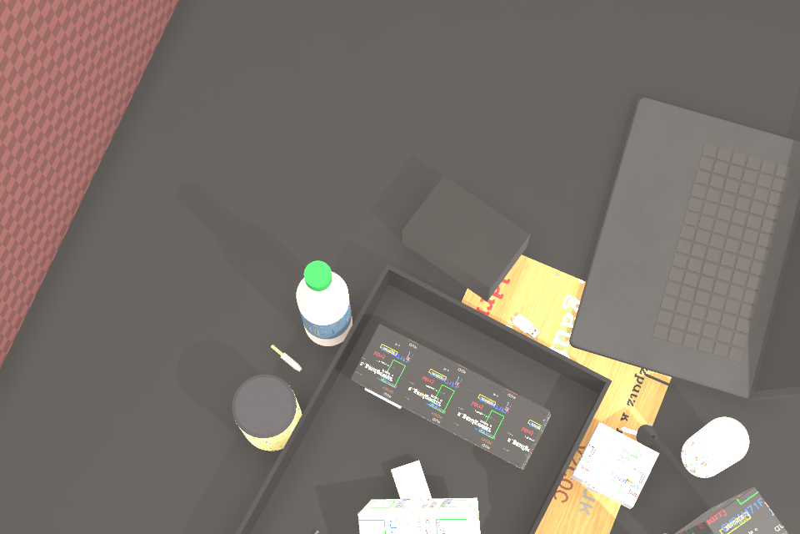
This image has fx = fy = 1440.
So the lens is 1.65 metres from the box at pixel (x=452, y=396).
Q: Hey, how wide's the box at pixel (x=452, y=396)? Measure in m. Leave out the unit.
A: 0.07
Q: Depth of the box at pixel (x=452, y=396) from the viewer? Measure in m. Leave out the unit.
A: 1.65
